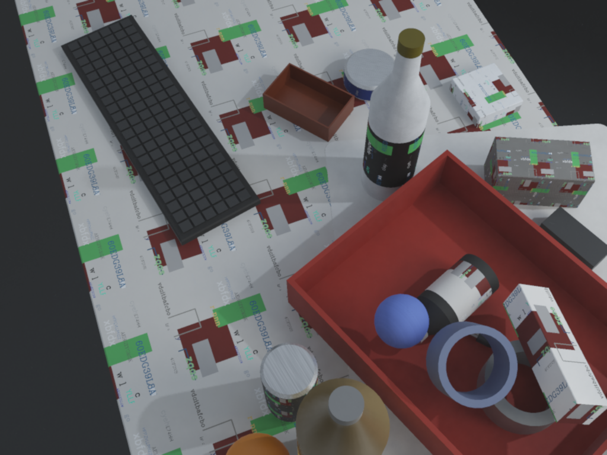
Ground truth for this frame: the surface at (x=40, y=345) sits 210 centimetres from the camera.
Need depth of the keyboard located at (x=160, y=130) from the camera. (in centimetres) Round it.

around 124 centimetres

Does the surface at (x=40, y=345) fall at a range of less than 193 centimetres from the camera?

no

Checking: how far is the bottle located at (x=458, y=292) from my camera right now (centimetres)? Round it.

around 103 centimetres

